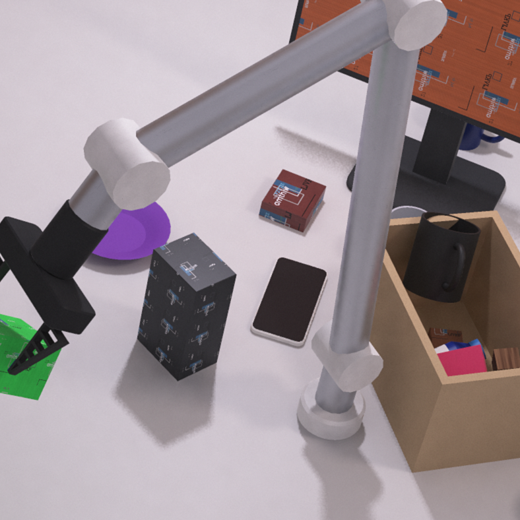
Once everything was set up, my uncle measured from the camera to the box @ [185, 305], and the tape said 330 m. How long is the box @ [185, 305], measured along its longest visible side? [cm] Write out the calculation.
330 m can't be right, so I'll go by the picture.
Depth ≈ 250.1 cm
Edge pixels: (169, 373), (200, 239)
Span in pixels = sqrt((200 - 169)^2 + (373 - 239)^2) = 138 px
Focal length ≈ 1920 px
True span = depth * span in pixels / focal length = 250.1 * 138 / 1920 = 18.0 cm
